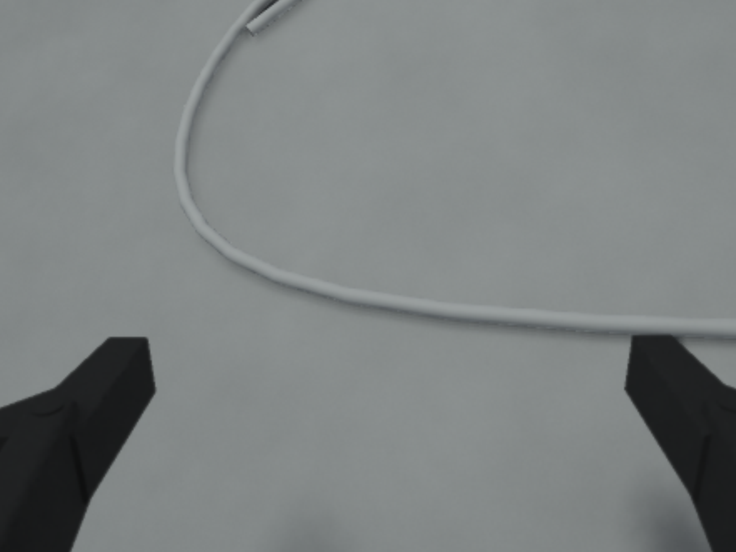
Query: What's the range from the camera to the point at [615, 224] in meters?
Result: 0.213 meters
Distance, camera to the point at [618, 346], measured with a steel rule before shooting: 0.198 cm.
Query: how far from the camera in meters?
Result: About 0.198 meters, going by the photo. Is 0.198 cm a typo?
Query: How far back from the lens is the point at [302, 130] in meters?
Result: 0.268 meters
